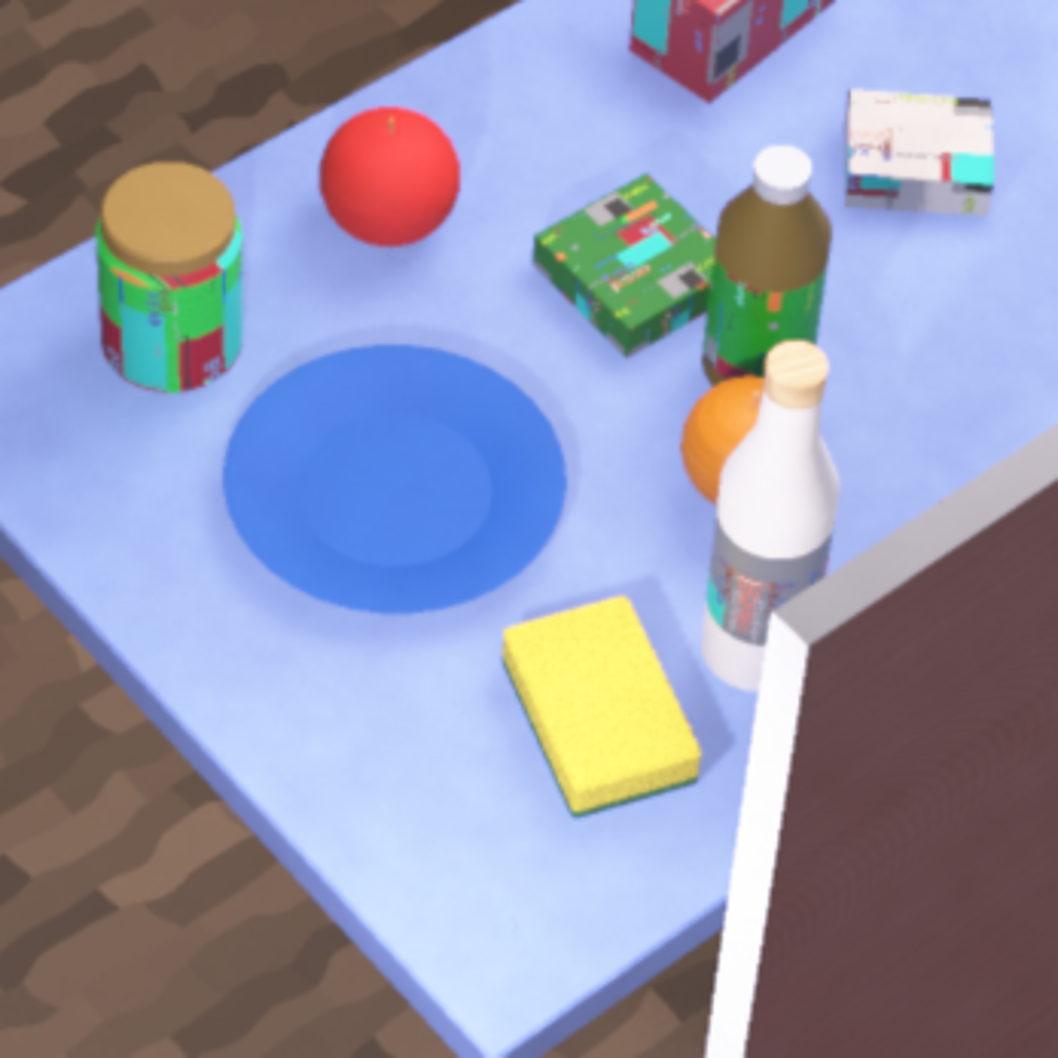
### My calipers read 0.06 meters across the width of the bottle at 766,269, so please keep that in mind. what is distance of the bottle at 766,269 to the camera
2.29 meters

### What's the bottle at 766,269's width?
0.06 meters

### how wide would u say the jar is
0.08 meters

